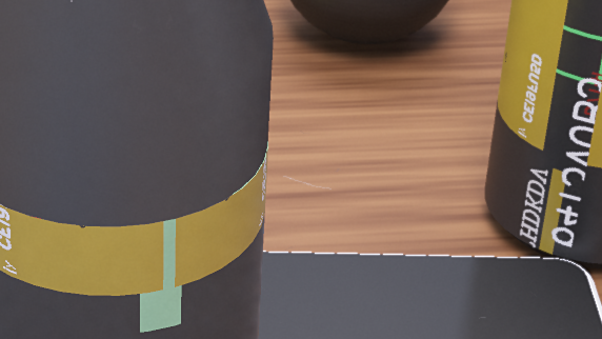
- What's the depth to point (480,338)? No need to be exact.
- around 0.42 m
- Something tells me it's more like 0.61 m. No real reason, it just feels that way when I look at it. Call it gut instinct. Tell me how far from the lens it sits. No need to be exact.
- around 0.42 m
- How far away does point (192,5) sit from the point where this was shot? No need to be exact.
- around 0.26 m
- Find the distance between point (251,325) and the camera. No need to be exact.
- around 0.31 m
